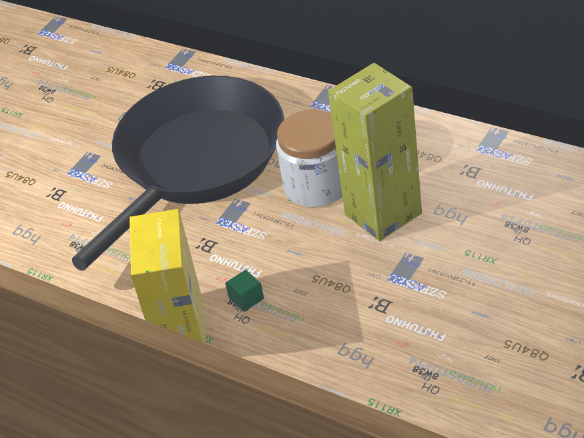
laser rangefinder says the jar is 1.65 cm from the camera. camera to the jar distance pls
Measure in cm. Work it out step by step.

1.65 cm can't be right, so I'll go by the picture.
Actual size ≈ 7.4 cm
Opposite edges: (279, 162), (336, 154)
Apparent size = √((336 - 279)² + (162 - 154)²) = 58 px
Focal length ≈ 1300 px
Depth = focal length × actual size / apparent size = 1300 × 7.4 / 58 = 165.9 cm
